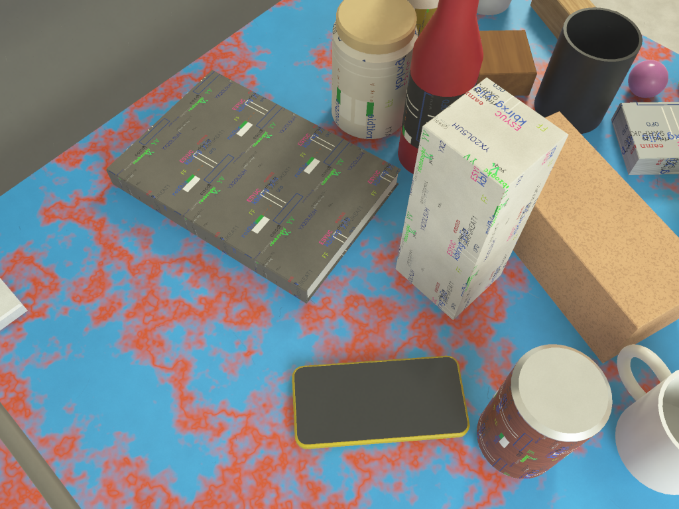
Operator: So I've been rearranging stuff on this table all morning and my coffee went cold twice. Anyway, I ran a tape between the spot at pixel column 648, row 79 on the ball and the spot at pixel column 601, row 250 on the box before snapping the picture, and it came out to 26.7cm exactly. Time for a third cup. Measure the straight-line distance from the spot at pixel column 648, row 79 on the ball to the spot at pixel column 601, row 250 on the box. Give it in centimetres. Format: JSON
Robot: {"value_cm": 26.7}
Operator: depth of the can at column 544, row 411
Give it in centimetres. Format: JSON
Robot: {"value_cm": 42.1}
